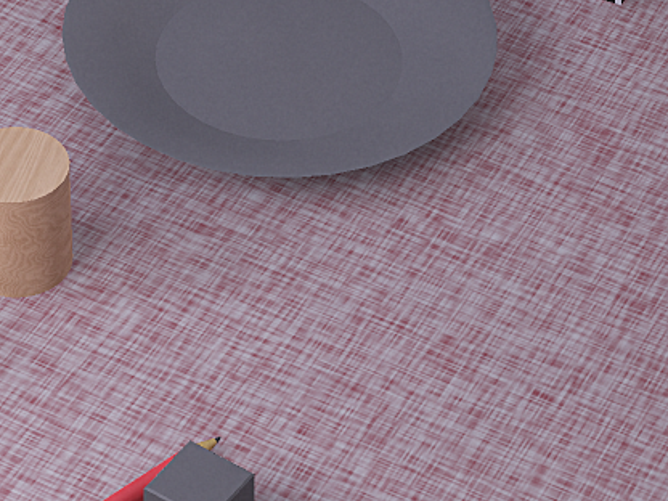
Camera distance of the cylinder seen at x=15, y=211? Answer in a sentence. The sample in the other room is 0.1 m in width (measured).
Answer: The distance from the camera to the cylinder seen at x=15, y=211 is 1.45 m.
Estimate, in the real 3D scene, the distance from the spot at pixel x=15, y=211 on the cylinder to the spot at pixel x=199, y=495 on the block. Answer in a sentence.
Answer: Measured point to point, the spot at pixel x=15, y=211 on the cylinder and the spot at pixel x=199, y=495 on the block are 0.18 m apart.
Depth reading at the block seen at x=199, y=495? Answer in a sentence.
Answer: The distance between the lens and the block seen at x=199, y=495 is 1.36 m.
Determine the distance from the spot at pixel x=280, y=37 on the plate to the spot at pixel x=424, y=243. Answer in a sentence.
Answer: The vector from the spot at pixel x=280, y=37 on the plate to the spot at pixel x=424, y=243 has a length of 0.17 m.
